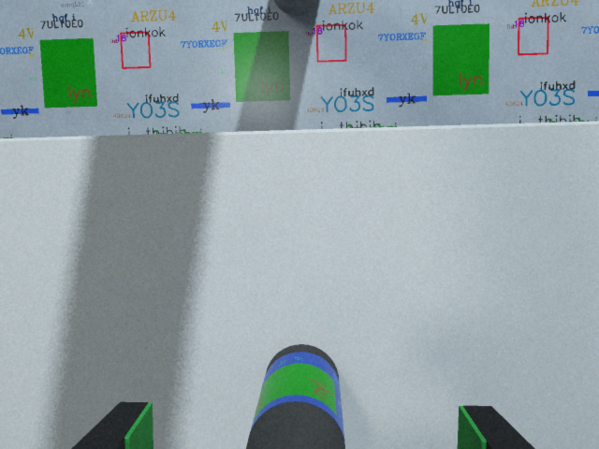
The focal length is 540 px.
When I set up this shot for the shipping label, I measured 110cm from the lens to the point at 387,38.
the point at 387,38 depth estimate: 110cm.
